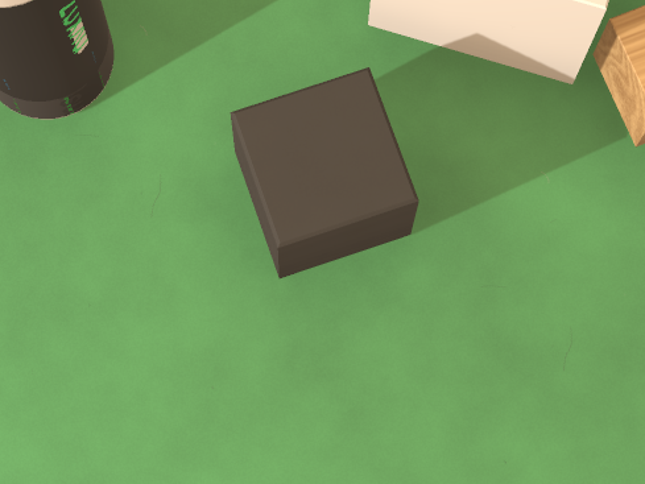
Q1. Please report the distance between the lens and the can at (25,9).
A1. approx. 628 millimeters

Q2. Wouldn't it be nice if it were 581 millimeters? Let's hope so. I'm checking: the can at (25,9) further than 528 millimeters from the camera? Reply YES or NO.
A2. YES

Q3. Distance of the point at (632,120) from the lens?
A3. approx. 738 millimeters

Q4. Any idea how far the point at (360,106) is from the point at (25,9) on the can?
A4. approx. 135 millimeters

